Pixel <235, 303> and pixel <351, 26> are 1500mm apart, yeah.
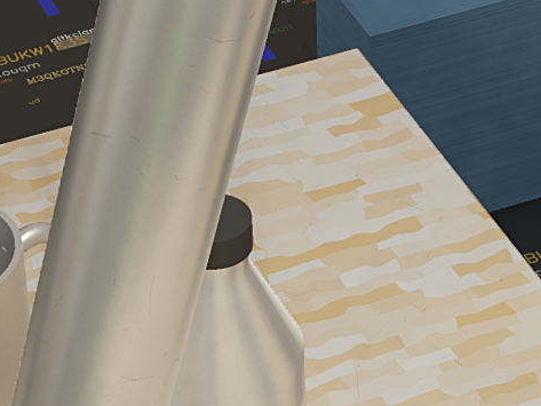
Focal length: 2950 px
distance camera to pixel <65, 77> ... 2925mm
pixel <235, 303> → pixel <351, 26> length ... 1500mm
